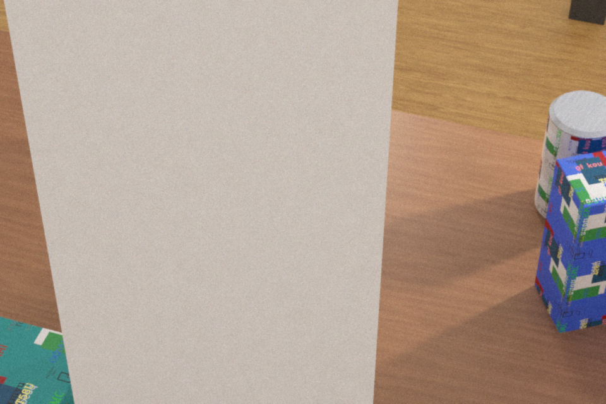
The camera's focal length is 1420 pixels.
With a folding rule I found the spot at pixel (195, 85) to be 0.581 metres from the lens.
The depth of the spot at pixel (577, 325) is 0.984 metres.
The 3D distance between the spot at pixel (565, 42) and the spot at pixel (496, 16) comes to 0.131 metres.
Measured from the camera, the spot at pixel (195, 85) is 0.581 metres away.
